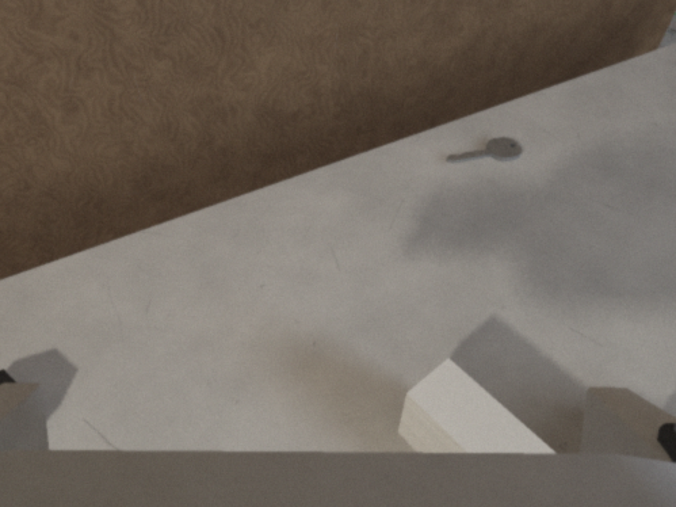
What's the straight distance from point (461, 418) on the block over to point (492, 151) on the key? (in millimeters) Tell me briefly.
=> approx 216 mm
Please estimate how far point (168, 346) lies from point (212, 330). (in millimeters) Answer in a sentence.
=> It's about 22 mm.
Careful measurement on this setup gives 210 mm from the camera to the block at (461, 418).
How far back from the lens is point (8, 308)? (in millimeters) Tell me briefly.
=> 285 mm from the camera.
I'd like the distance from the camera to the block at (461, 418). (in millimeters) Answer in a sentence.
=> No need to estimate: it's 210 mm.
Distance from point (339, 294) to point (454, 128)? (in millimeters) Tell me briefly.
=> Straight line: 175 mm.
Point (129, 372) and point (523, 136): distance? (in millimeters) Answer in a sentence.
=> It comes to 303 mm.
